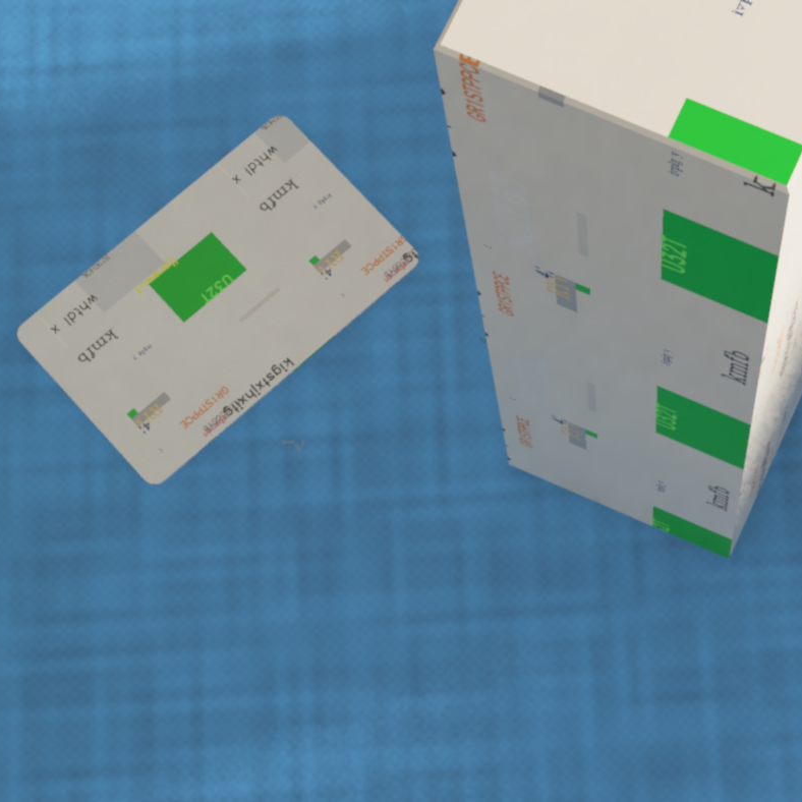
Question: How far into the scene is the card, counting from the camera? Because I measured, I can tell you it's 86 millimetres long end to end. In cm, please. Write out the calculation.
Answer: True size = 8.6 cm (given)
Edges: (83, 411), (350, 183)
Size in the image = √((350 - 83)² + (411 - 183)²) = 351 px
Focal length ≈ 2390 px
Depth = focal length · true size / size in the image = 2390 · 8.6 / 351 = 58.6 cm
